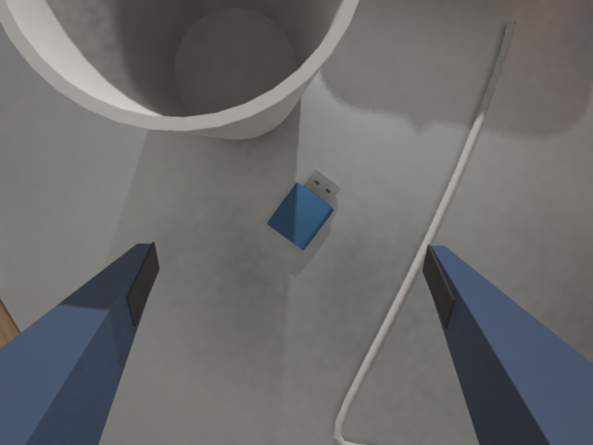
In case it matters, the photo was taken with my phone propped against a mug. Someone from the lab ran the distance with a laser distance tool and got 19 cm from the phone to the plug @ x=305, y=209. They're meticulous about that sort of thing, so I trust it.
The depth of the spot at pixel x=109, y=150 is 19.6 cm.
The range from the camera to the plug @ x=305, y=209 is 19 cm.
